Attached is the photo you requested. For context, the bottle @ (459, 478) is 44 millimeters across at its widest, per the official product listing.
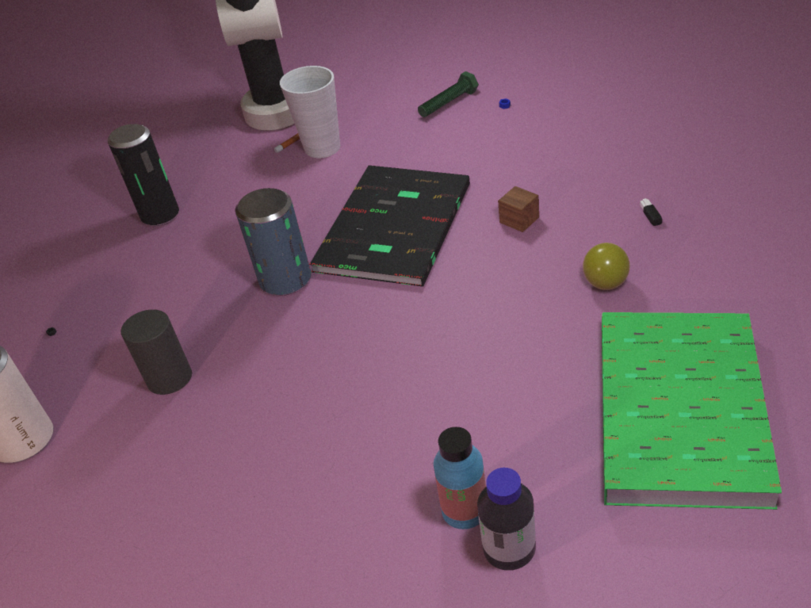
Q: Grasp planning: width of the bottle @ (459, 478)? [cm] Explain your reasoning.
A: Physical size = 4.4 cm (from the question)
So the width is 4.4 cm.
